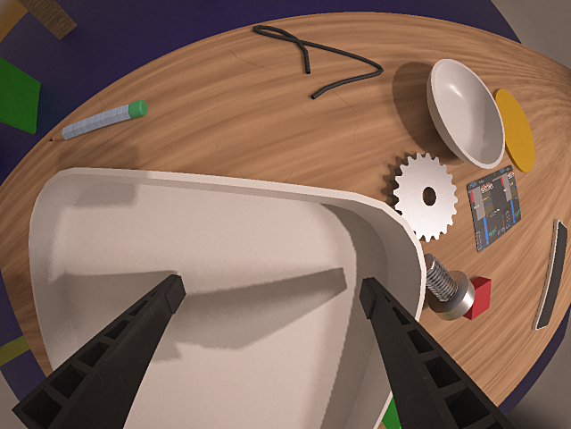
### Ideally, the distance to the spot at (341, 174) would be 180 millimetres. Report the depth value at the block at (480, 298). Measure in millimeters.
116 millimetres, roughly.

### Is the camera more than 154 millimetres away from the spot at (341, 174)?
No

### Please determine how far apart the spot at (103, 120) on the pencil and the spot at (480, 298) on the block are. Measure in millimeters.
approx 280 millimetres

